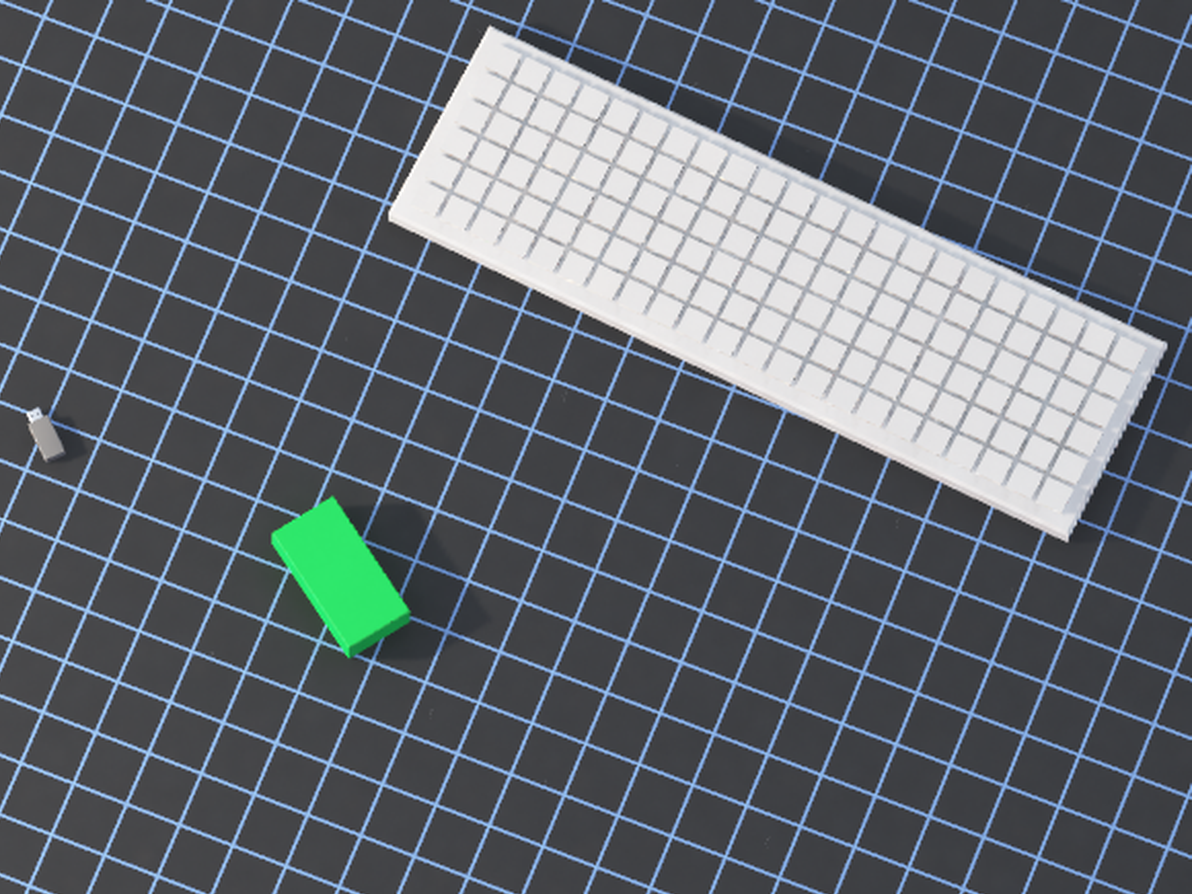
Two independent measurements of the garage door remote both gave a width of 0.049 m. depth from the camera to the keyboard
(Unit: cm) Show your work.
Actual size ~ 13.1 cm
Edge pixels: (729, 382), (823, 183)
Size in pixels = sqrt((823 - 729)**2 + (382 - 183)**2) = 220 px
Focal length ~ 7850 px
Depth = focal length * actual size / size in pixels = 7850 * 13.1 / 220 = 467.4 cm
